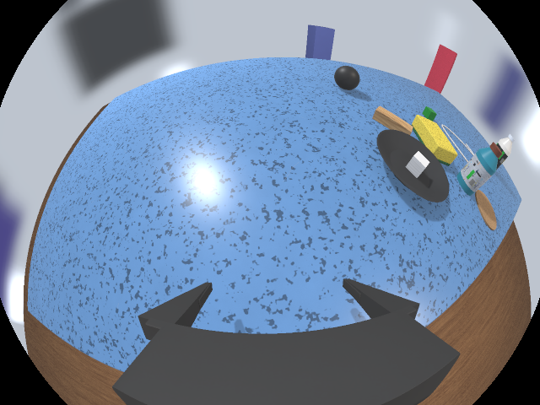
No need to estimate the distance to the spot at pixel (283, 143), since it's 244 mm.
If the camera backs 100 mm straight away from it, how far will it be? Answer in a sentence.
That would be 344 mm.
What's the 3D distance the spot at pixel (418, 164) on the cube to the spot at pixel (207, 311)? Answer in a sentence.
Between the spot at pixel (418, 164) on the cube and the spot at pixel (207, 311), the distance is 327 mm.
